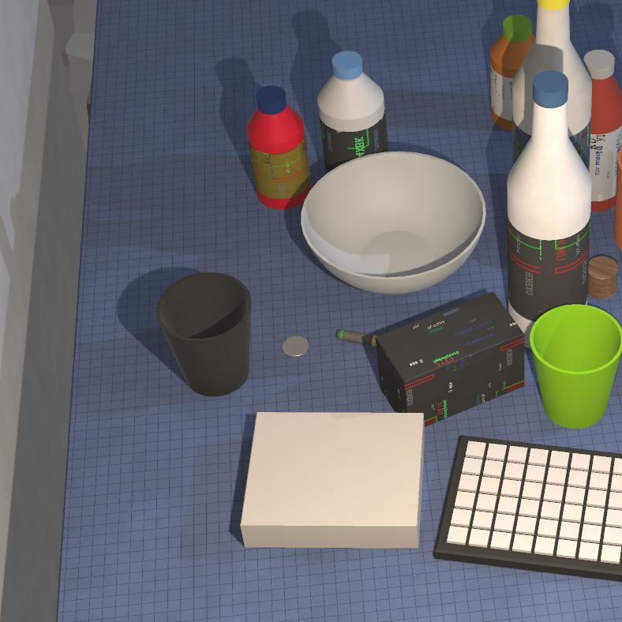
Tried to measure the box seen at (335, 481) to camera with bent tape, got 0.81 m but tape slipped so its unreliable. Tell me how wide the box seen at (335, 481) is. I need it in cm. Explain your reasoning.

Distance from the camera ≈ 149.1 cm
Endpoints: (247, 479), (422, 480)
Span in the image = sqrt((422 - 247)^2 + (480 - 479)^2) = 175 px
Focal length ≈ 1700 px
Actual span = distance from the camera * span in the image / focal length = 149.1 * 175 / 1700 = 15.3 cm
